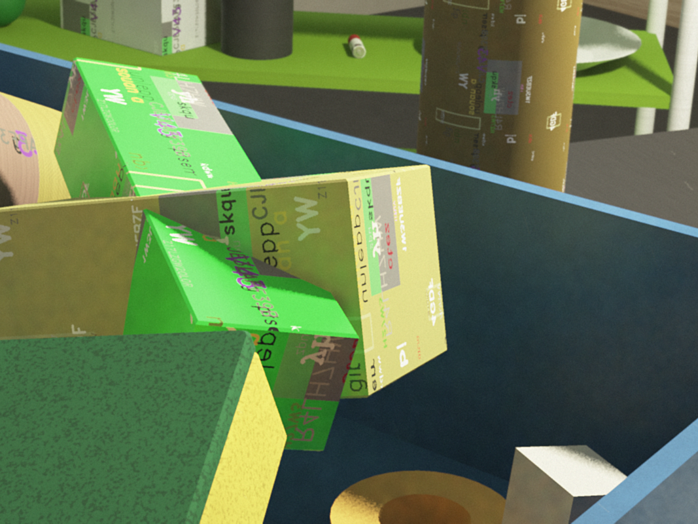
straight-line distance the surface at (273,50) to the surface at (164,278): 127 centimeters.
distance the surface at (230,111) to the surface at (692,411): 22.1 centimeters.
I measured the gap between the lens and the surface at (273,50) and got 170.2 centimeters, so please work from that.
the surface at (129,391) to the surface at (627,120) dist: 303.6 centimeters.
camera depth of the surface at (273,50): 170.2 centimeters.
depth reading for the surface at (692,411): 54.3 centimeters.
